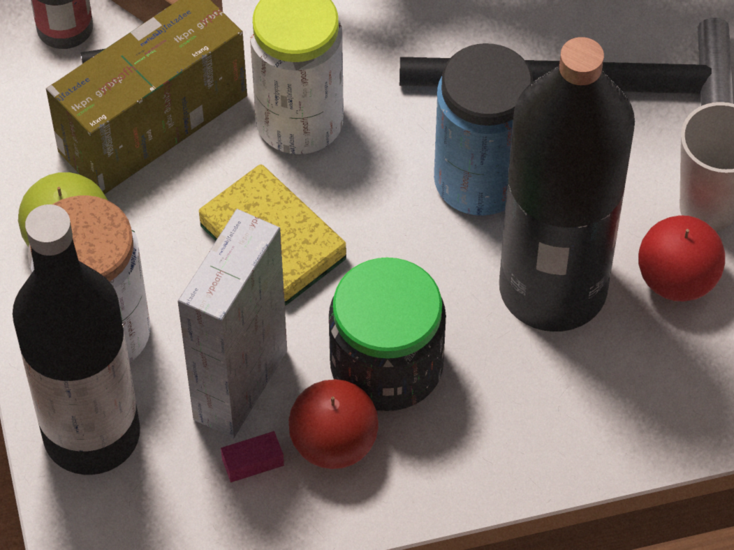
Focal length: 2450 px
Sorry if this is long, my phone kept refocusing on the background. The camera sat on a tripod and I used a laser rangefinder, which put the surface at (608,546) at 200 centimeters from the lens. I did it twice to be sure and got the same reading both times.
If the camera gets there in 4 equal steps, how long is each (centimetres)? 50 centimeters.
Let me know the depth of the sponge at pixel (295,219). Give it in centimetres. 153 centimeters.
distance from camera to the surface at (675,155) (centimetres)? 157 centimeters.
